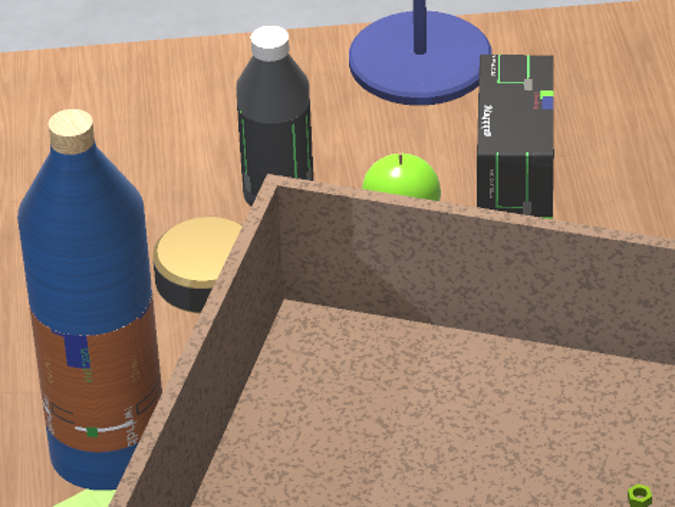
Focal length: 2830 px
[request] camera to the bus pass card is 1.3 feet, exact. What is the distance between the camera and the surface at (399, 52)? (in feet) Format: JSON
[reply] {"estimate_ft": 8.1}
